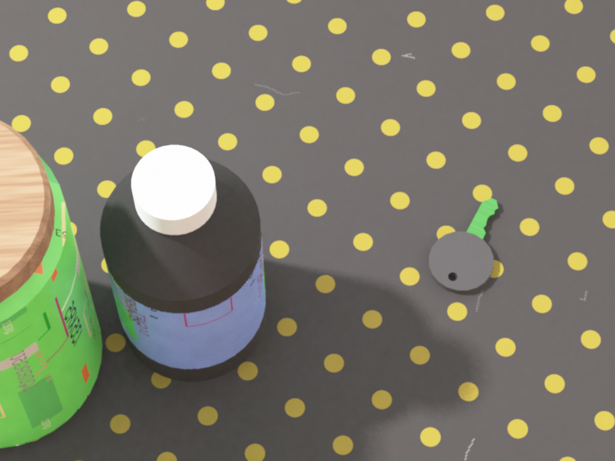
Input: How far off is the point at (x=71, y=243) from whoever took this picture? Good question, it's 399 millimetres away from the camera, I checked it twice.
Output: 399 millimetres
